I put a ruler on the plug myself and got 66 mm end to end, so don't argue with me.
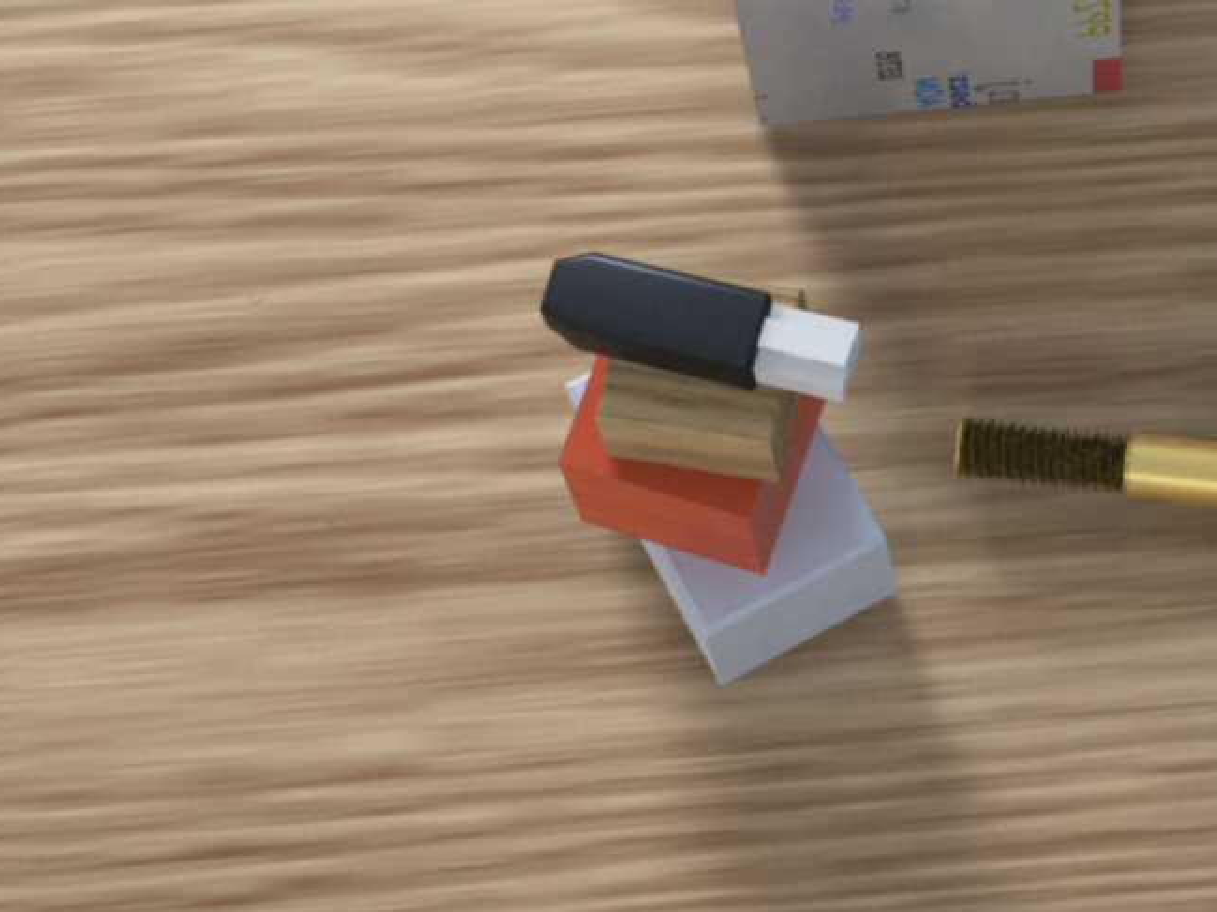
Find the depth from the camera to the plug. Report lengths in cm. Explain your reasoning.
Real span = 6.6 cm (your figure)
Edges: (546, 291), (854, 363)
Apparent span = √((854 - 546)² + (363 - 291)²) = 316 px
Focal length ≈ 4540 px
Depth = focal length · real span / apparent span = 4540 · 6.6 / 316 = 94.8 cm
